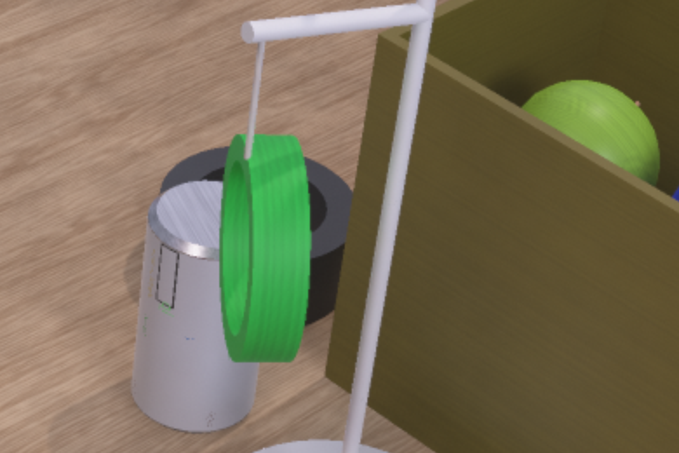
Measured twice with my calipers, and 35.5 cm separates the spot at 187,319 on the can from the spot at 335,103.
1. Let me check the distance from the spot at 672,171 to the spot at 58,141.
37.6 cm
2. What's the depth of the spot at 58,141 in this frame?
152.9 cm from the camera.
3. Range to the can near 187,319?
127.9 cm from the camera.
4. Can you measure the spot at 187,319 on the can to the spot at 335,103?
The answer is 35.5 cm.
